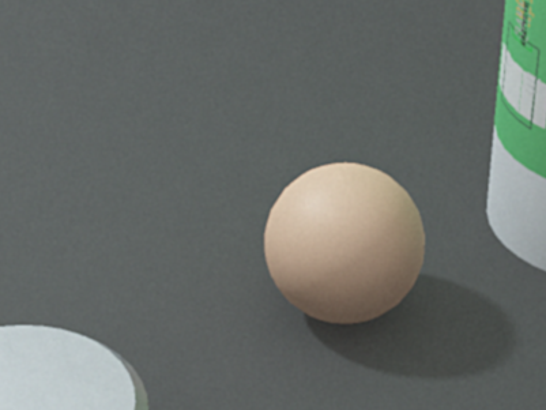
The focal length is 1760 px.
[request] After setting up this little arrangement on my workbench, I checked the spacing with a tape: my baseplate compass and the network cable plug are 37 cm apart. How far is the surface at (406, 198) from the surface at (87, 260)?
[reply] 12.8 cm
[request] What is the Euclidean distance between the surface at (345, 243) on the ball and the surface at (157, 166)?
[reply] 14 cm
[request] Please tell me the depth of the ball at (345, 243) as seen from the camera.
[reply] 59.7 cm
